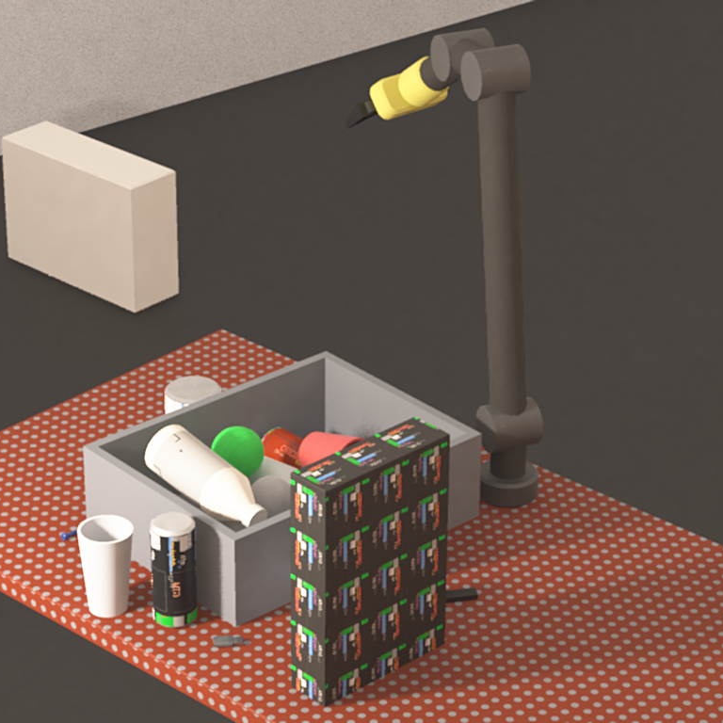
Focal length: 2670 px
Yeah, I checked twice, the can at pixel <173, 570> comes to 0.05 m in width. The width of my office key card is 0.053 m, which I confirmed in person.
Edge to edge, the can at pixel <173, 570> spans 0.05 m.
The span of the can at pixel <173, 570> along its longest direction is 0.14 m.
